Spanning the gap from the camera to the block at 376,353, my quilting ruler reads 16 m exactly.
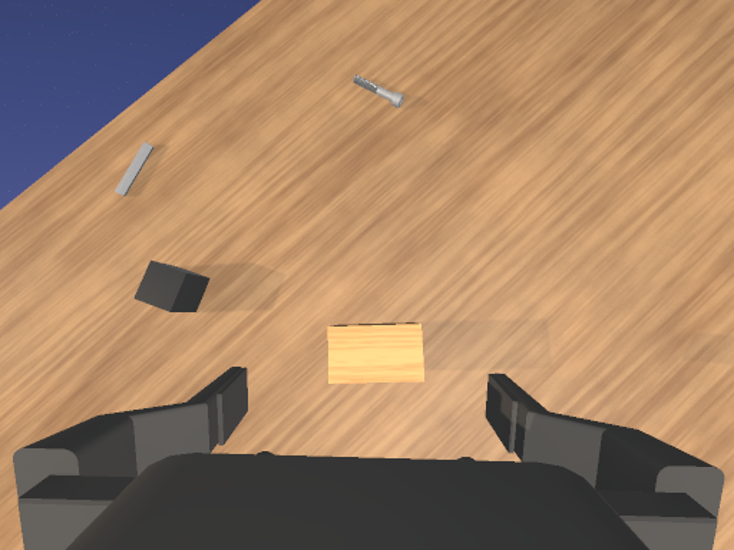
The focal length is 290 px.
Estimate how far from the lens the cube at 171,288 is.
18.7 cm.

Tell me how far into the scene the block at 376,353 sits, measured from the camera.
That 16 m doesn't fit this picture. I'd estimate 16.3 cm.

